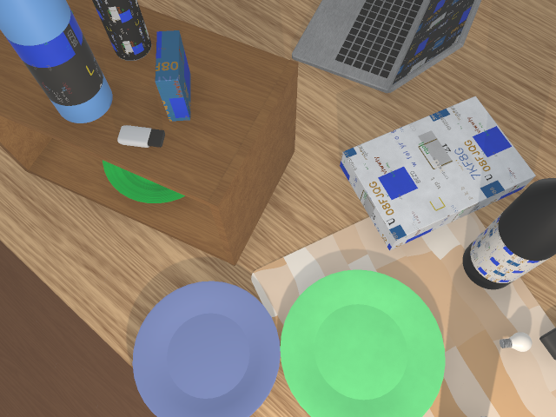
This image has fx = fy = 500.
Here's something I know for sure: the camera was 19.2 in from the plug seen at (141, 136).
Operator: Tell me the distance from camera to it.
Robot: That's given as 19.2 in.
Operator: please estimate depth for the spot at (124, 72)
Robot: That's 20.9 in.
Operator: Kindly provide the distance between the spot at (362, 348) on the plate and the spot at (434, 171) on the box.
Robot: 9.4 in
